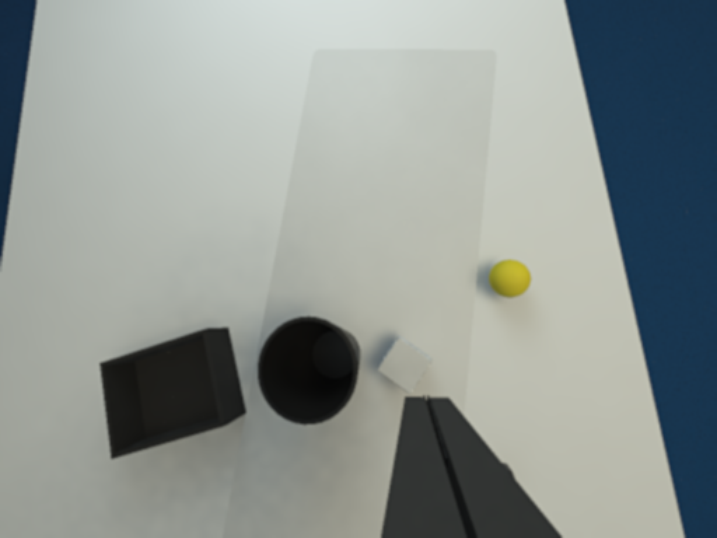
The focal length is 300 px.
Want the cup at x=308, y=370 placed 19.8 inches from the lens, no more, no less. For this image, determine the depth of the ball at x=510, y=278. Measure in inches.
approx. 10.1 inches
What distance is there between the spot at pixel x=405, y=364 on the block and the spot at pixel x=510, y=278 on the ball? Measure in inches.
approx. 4.6 inches
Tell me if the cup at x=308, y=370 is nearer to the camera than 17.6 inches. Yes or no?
yes
